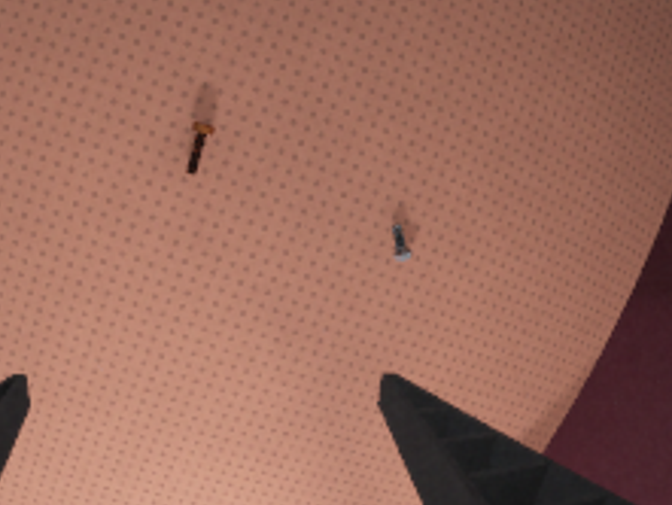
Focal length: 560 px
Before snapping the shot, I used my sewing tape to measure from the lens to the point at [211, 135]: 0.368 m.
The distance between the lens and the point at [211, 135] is 0.368 m.
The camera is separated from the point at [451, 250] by 0.439 m.
